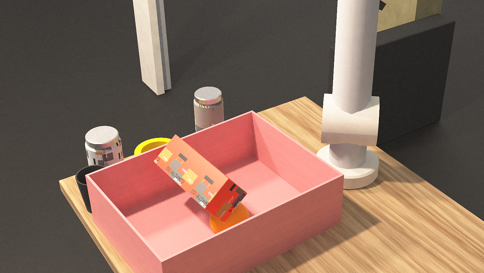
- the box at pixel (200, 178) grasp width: 0.07 m
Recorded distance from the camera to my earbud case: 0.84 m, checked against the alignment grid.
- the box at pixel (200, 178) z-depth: 1.27 m
